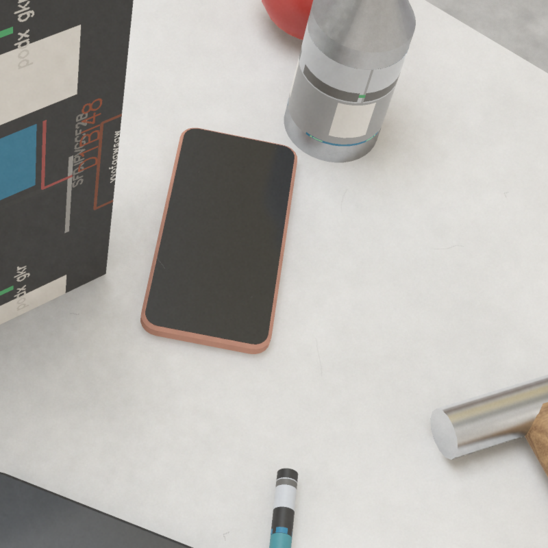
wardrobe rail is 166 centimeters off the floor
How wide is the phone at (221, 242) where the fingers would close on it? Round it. about 7 centimeters
